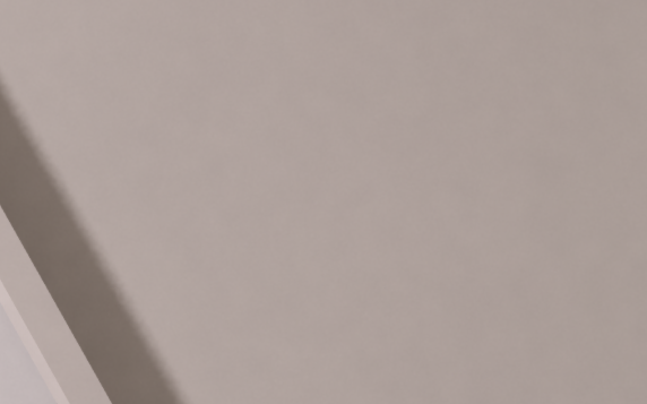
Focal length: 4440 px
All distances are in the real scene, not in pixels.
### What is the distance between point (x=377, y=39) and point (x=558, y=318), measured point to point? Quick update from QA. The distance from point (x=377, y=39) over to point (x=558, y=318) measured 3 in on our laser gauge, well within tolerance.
3 in

